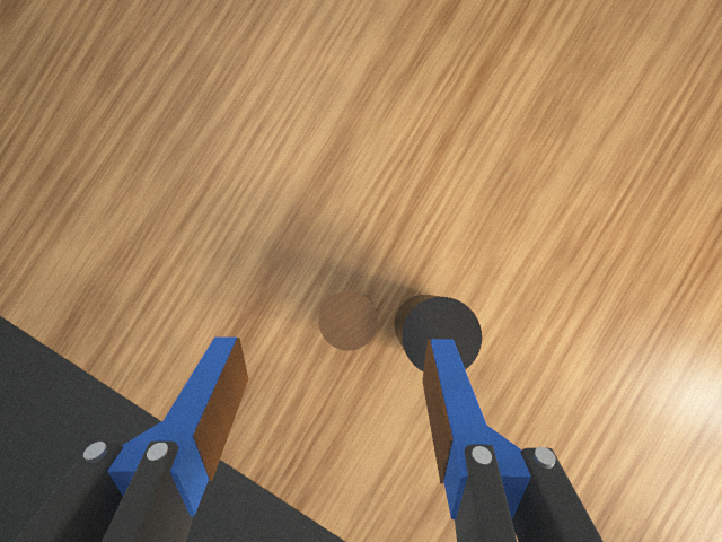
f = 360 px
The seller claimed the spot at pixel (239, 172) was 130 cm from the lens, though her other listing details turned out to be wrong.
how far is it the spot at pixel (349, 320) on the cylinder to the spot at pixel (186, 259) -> about 15.6 cm
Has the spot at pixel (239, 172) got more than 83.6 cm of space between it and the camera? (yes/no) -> no
